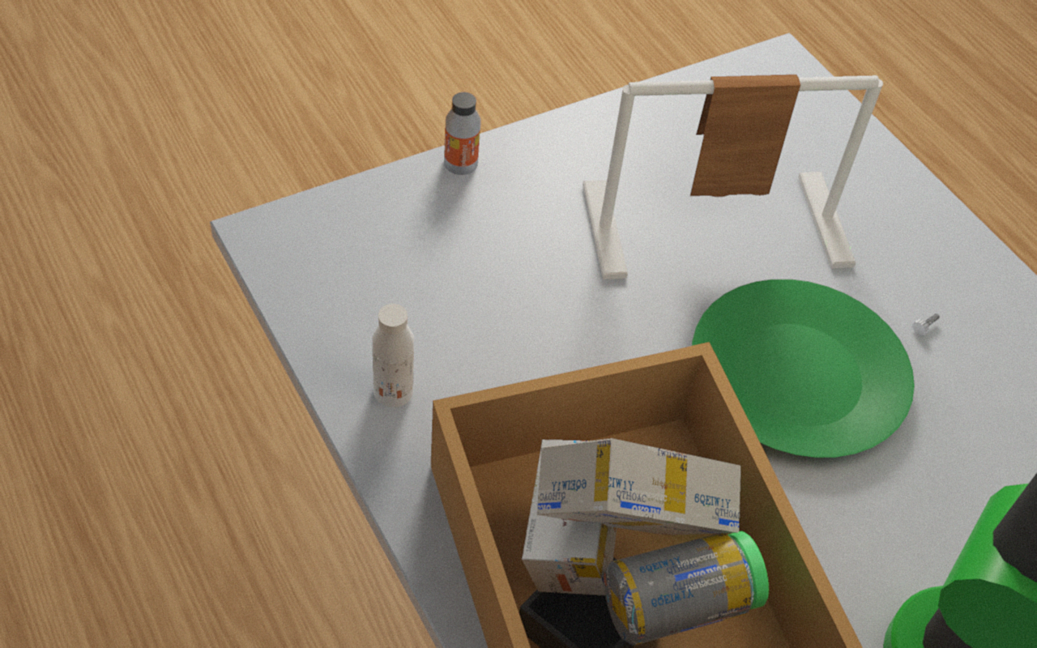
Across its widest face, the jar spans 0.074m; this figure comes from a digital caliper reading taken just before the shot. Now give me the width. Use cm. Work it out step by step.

Real size = 7.4 cm (your figure)
Answer: 7.4 cm
